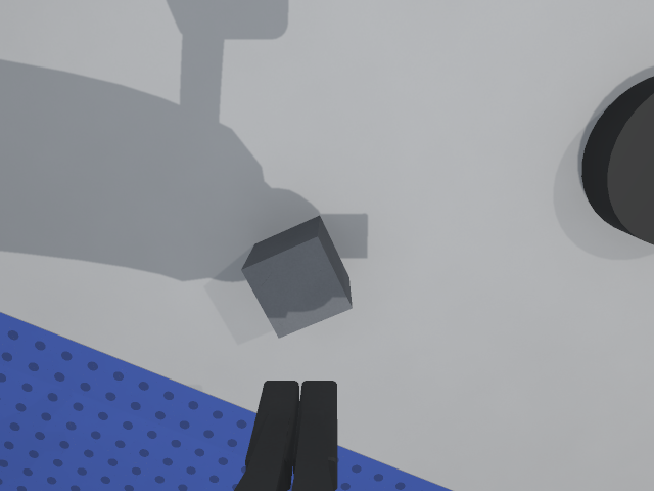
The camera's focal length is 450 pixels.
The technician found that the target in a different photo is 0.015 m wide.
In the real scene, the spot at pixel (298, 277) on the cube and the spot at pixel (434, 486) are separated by 1.07 m, point to point.
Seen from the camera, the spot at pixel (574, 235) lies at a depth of 0.2 m.
